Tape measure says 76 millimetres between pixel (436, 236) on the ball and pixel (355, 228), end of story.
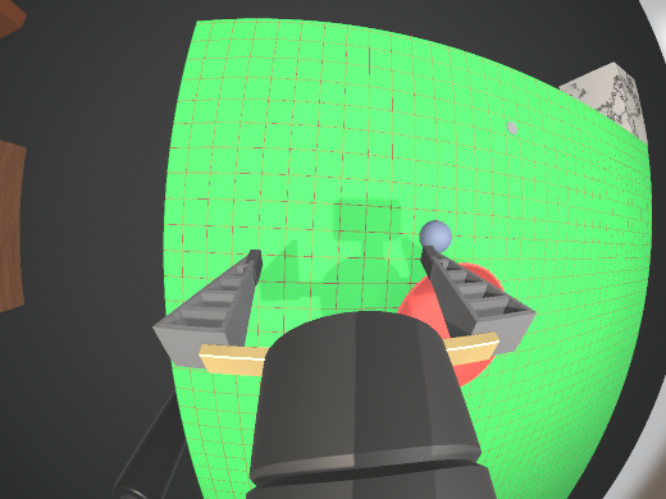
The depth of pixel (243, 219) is 262 millimetres.
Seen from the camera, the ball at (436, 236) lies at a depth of 257 millimetres.
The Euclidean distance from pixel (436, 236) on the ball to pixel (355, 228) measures 76 millimetres.
